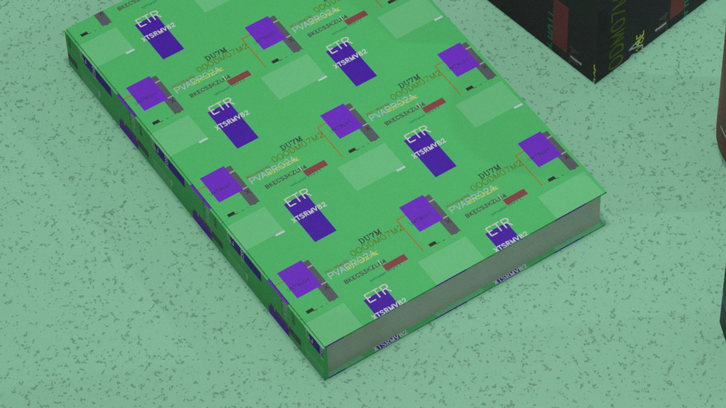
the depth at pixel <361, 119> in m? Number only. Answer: 1.41
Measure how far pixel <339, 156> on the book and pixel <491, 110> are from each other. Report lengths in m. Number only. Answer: 0.07
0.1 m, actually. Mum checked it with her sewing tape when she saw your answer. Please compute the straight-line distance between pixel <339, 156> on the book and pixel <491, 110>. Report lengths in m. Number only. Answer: 0.1
